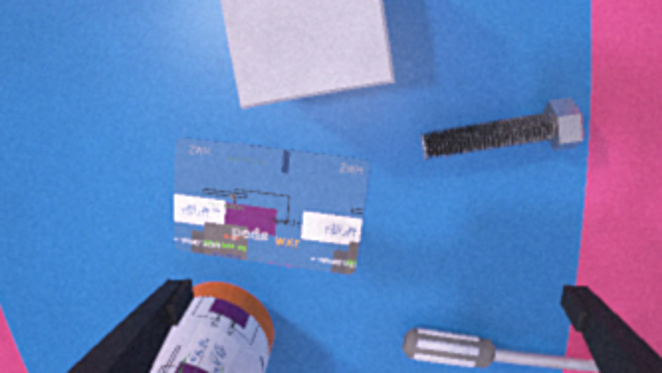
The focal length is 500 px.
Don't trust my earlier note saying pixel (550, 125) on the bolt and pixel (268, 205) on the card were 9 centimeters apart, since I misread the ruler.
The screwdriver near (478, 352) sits 21.9 centimeters from the camera.
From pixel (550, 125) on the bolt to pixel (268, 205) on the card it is 12.3 centimeters.
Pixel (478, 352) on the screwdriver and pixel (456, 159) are 9.1 centimeters apart.
